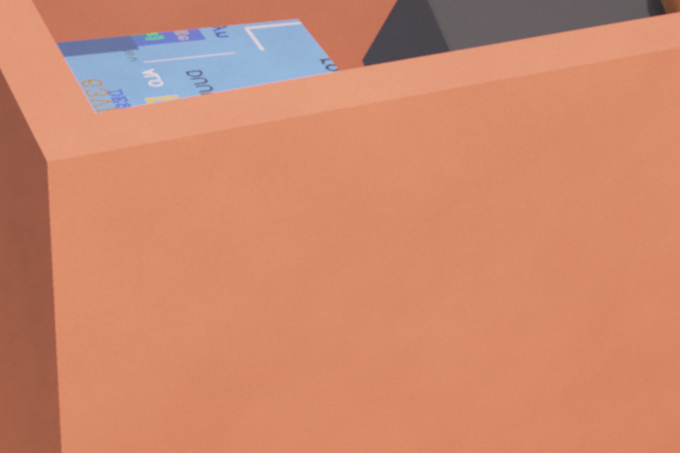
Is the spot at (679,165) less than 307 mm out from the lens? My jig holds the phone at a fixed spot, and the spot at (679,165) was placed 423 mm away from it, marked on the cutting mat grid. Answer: No
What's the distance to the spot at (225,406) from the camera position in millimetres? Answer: 406 mm.
